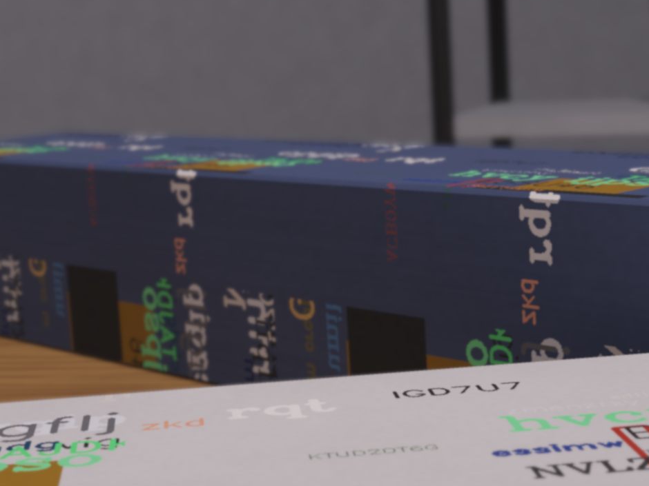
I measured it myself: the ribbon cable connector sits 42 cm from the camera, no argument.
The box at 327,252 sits 24.5 cm from the camera.
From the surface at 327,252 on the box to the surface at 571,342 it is 4.9 cm.
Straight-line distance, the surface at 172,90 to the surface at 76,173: 329.8 cm.
